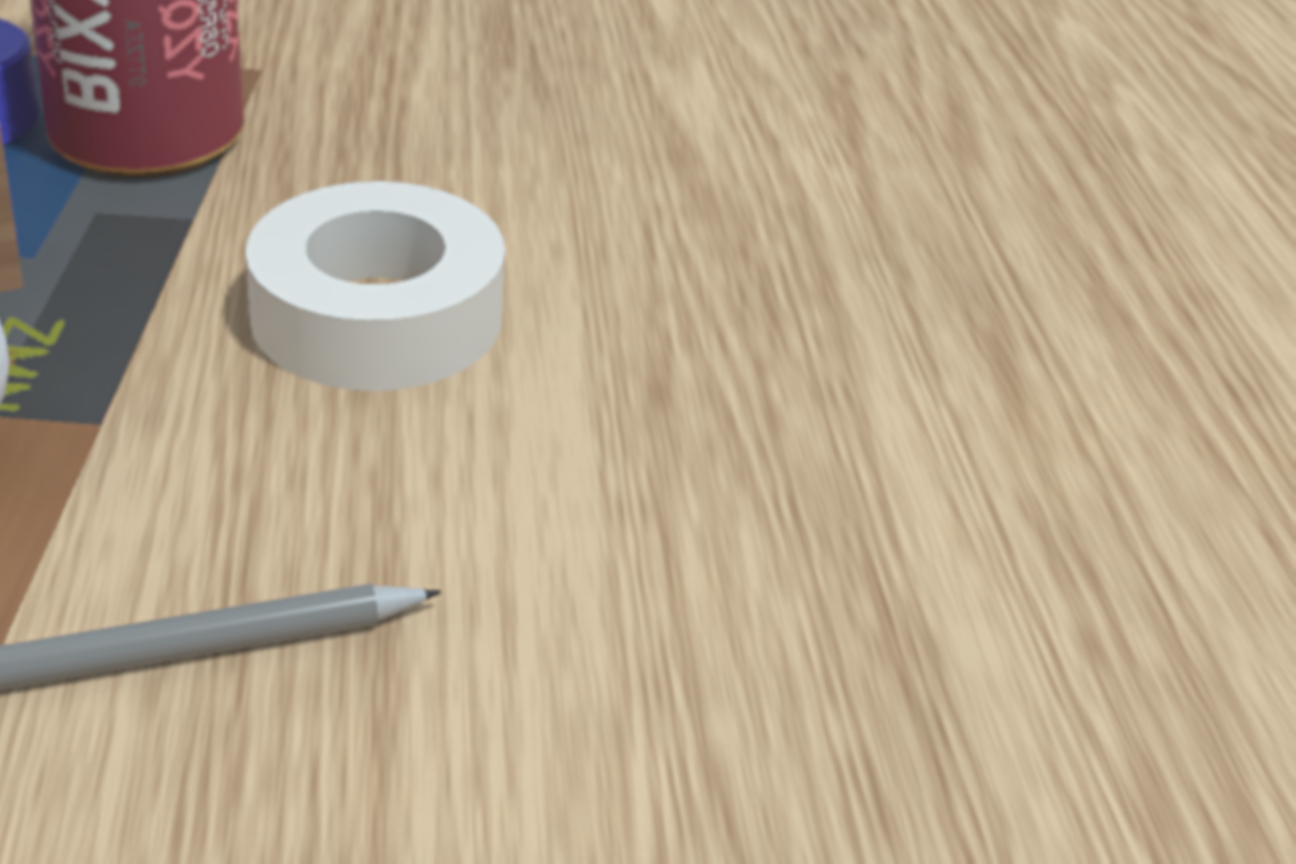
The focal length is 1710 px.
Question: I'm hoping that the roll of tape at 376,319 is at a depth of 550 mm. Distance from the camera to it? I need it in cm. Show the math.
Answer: True span ≈ 5.6 cm
Opposite edges: (249, 286), (501, 286)
Span in pixels = 501 − 249 = 252 px
Depth = focal length × true span / span in pixels = 1710 × 5.6 / 252 = 38.0 cm
